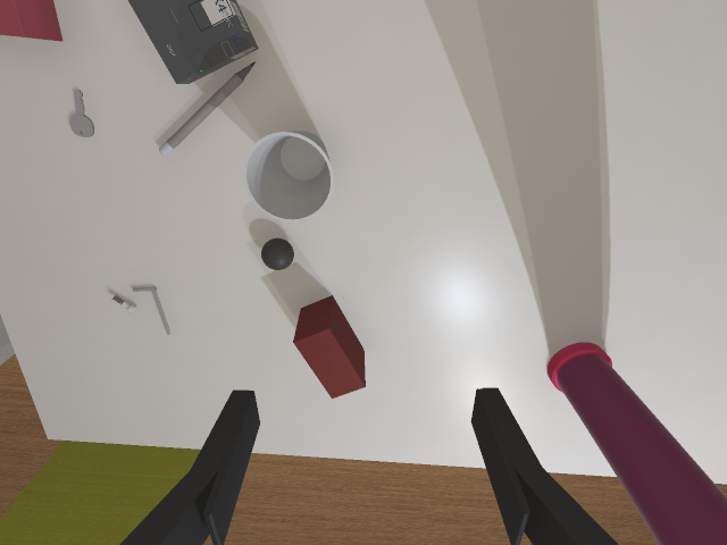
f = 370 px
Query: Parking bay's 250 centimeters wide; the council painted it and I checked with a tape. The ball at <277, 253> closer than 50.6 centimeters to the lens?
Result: yep
